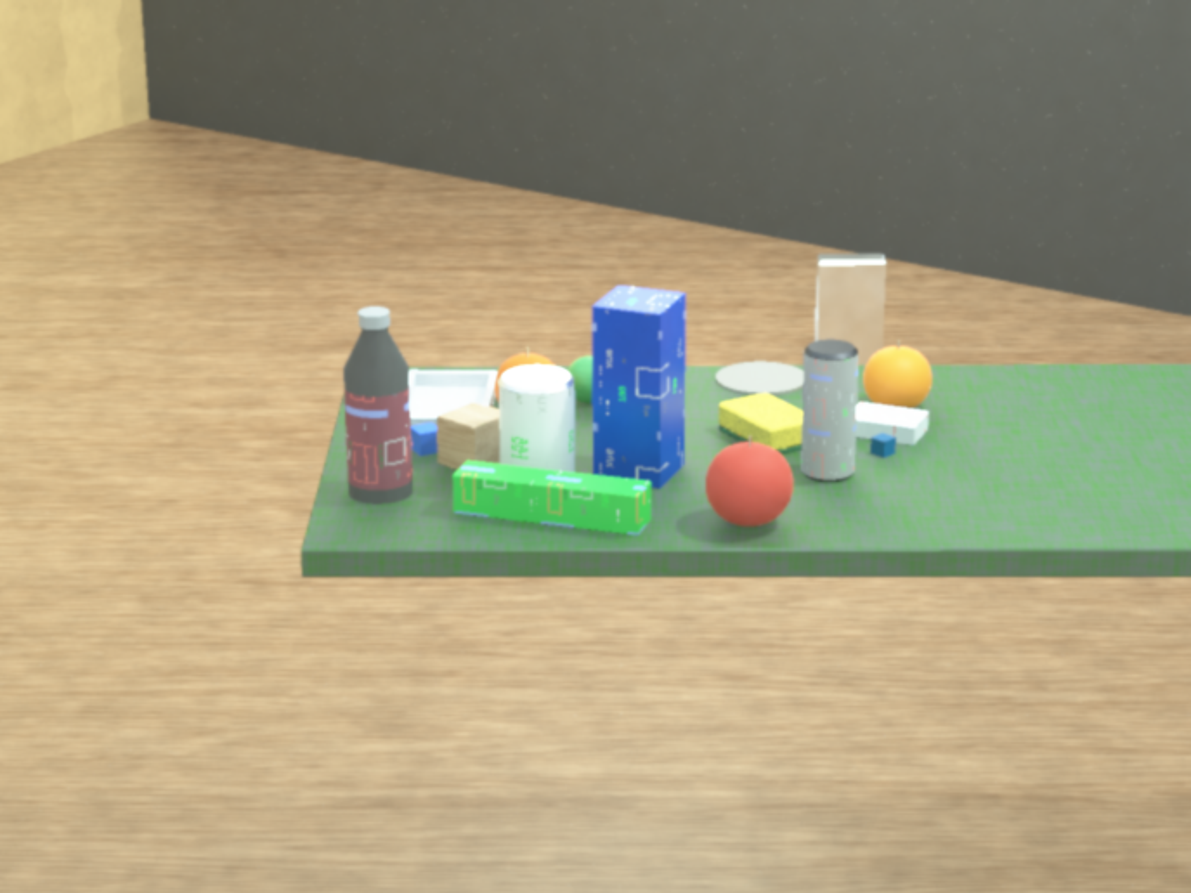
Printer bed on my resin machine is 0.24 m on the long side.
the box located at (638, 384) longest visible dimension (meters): 0.19
